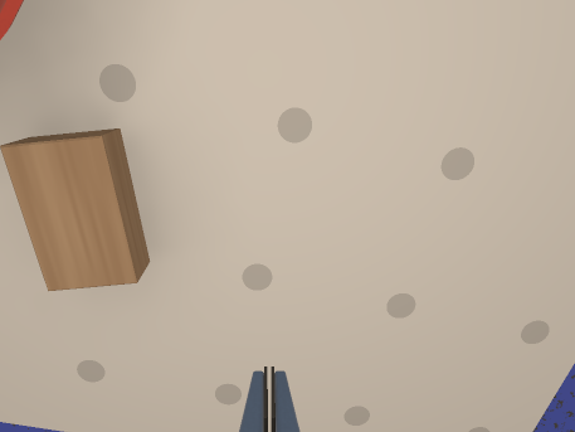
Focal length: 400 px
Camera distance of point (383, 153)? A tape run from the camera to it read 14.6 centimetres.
14.6 centimetres
